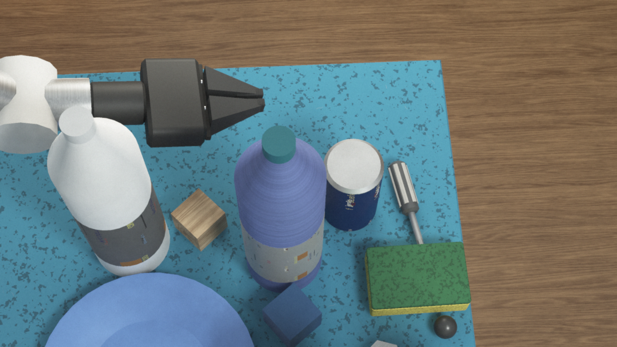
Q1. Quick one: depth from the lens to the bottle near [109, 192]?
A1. Relative to the camera, the bottle near [109, 192] sits at a depth of 89.4cm.

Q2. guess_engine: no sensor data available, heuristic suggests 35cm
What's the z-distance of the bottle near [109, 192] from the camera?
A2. The bottle near [109, 192] has a depth from the camera of 89.4cm.

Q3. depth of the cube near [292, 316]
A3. Relative to the camera, the cube near [292, 316] sits at a depth of 104.3cm.

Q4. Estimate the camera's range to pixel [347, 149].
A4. Pixel [347, 149] sits 104.1cm from the camera.

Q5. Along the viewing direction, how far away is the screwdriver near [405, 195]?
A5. In camera coordinates, the screwdriver near [405, 195] has a depth of 112.8cm.

